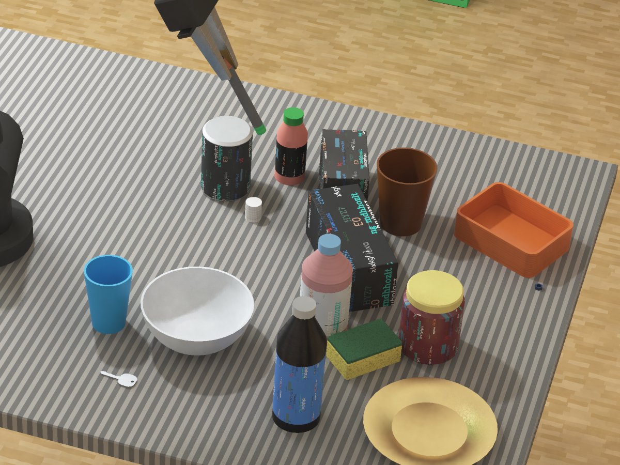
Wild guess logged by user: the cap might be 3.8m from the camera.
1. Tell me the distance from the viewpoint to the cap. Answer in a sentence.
I'd say 2.98m.
